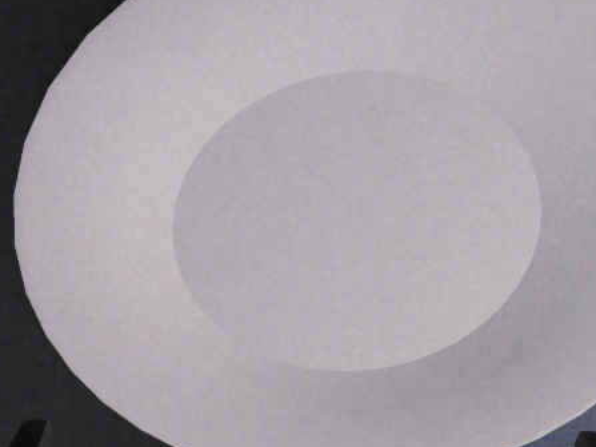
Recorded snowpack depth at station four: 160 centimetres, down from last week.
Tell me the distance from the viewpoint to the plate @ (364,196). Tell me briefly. 21.7 centimetres or so.
